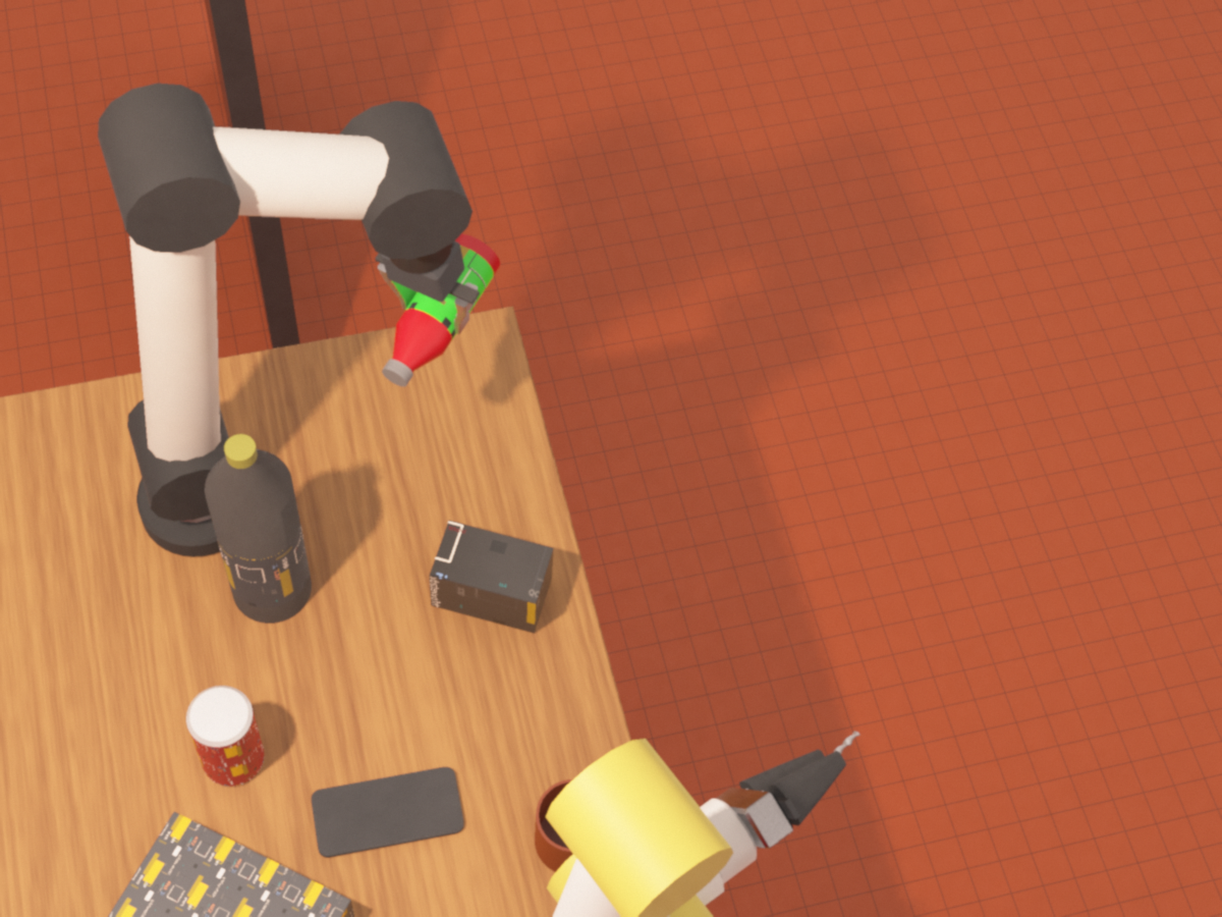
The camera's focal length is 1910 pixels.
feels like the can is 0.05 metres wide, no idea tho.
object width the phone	0.07 metres
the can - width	0.06 metres
